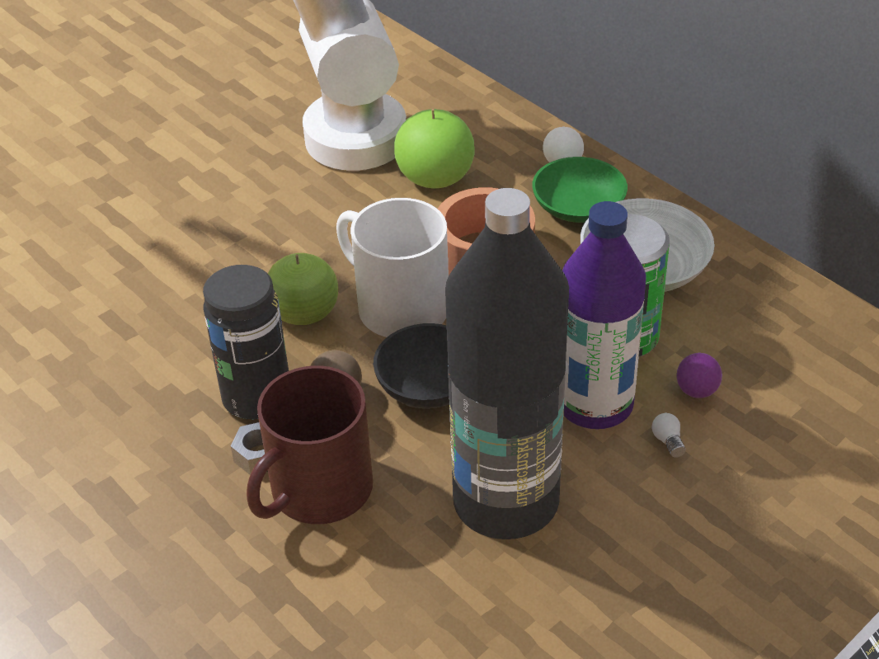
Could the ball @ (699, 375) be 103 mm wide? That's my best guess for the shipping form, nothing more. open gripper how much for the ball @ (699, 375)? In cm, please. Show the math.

Distance ≈ 121.9 cm
Opposite edges: (683, 359), (714, 391)
Span in pixels = √((714 - 683)² + (391 - 359)²) = 45 px
Focal length ≈ 1400 px
Real span = distance × span in pixels / focal length = 121.9 × 45 / 1400 = 3.9 cm
